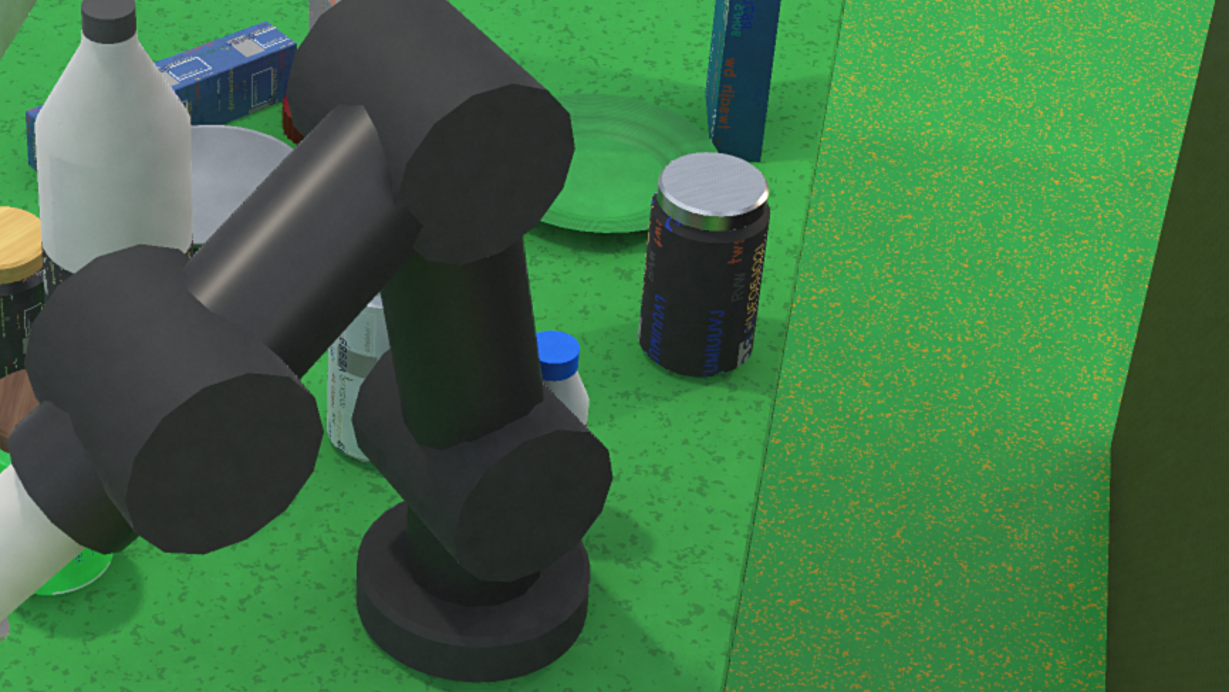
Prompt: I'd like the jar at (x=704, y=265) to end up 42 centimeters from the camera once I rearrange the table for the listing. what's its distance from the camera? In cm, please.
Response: 171 centimeters

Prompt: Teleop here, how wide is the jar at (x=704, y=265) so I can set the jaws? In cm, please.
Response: 7 centimeters

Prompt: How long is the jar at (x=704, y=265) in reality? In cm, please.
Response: 14 centimeters

